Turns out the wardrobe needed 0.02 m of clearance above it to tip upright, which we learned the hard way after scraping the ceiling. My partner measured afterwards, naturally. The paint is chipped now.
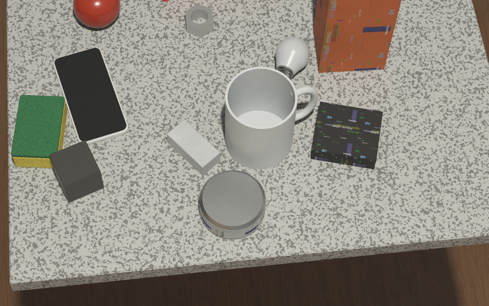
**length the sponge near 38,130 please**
0.1 m

